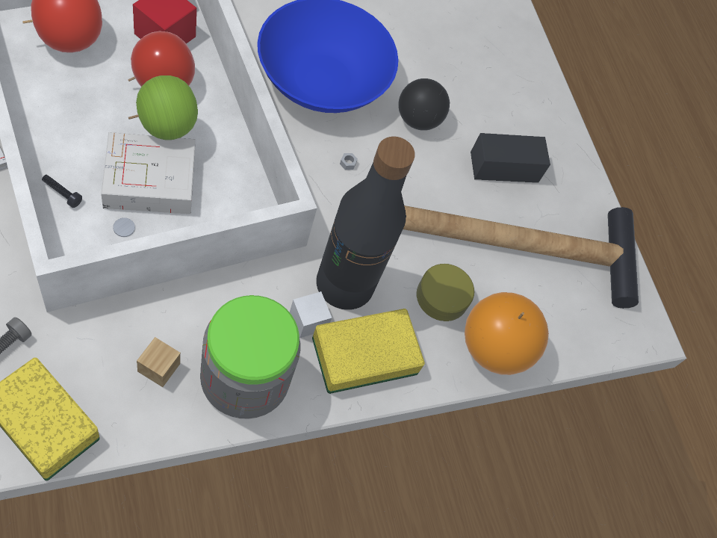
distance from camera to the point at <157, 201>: 87.6 cm
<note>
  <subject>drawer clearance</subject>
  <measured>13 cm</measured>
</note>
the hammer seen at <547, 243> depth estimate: 94 cm
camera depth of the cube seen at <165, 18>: 94.9 cm
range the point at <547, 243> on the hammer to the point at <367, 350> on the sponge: 23.8 cm
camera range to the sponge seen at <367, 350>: 84 cm
